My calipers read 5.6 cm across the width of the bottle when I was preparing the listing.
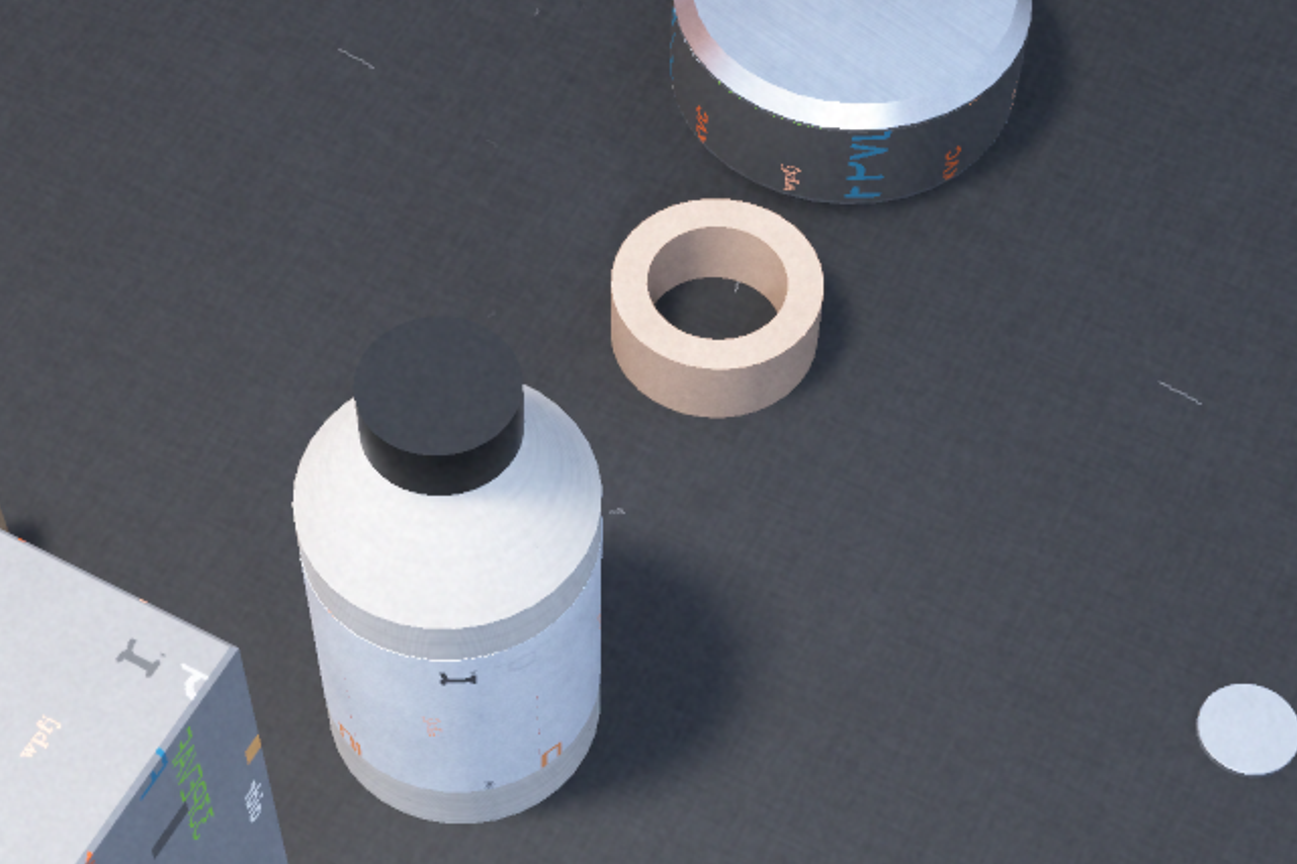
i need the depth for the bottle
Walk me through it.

True size = 5.6 cm (from the question)
Opposite edges: (302, 569), (599, 569)
Apparent size = 599 - 302 = 297 px
Focal length ≈ 2690 px
Depth = focal length · true size / apparent size = 2690 · 5.6 / 297 = 50.7 cm
